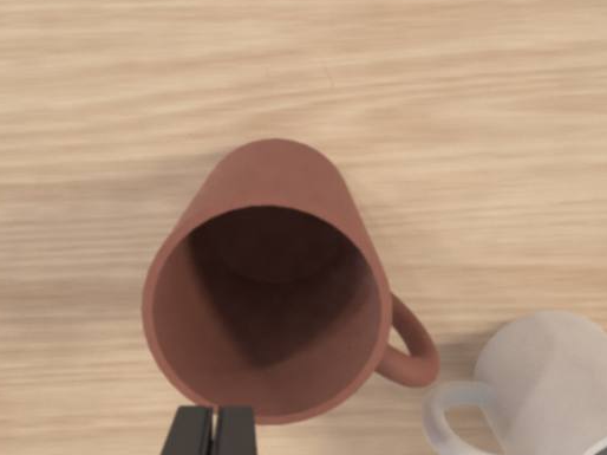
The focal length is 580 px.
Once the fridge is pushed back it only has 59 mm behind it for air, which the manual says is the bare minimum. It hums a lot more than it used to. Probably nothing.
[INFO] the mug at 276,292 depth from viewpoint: 261 mm.
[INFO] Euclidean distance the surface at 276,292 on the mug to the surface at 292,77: 94 mm.
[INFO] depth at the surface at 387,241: 271 mm.
